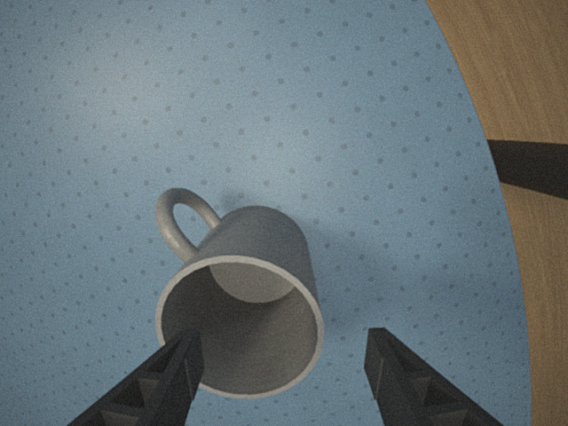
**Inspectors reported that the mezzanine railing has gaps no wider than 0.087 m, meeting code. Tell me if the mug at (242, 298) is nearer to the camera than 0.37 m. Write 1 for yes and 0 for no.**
1

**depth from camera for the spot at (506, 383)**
About 0.297 m

